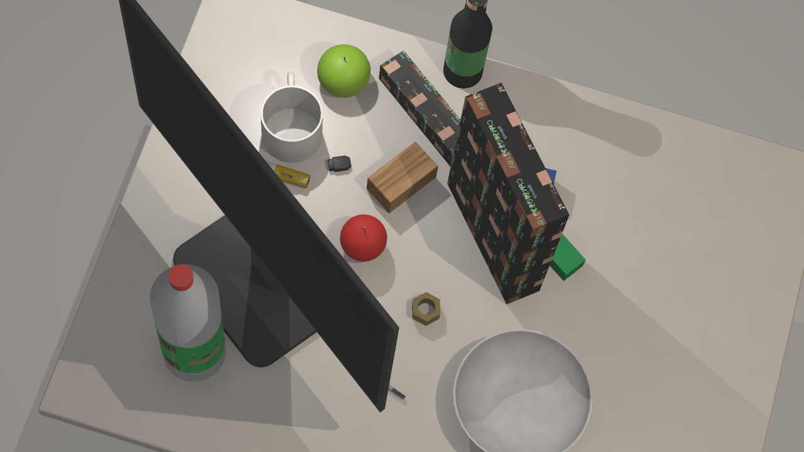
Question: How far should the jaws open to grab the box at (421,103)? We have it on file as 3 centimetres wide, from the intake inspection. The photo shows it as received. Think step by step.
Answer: Actual span = 3.0 cm (as stated)
So the width is 3.0 cm.
